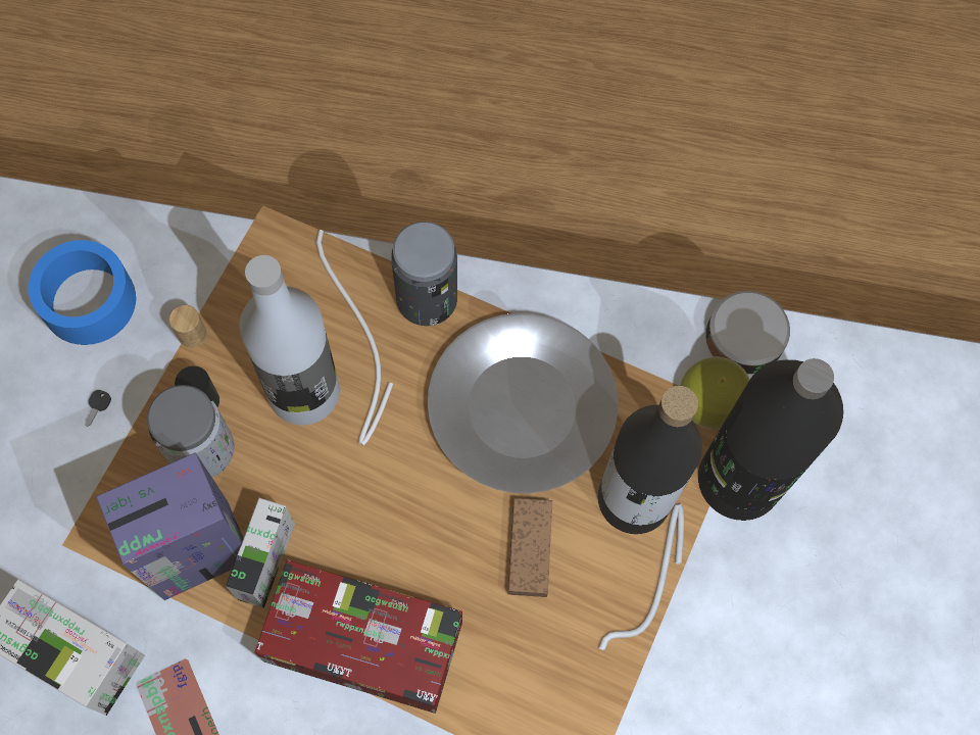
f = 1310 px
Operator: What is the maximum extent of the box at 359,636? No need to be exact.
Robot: 0.2 meters
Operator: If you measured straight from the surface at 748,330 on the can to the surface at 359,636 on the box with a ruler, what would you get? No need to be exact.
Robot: 0.5 meters
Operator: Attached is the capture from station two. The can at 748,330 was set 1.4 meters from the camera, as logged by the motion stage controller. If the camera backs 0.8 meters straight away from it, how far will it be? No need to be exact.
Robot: 2.2 meters
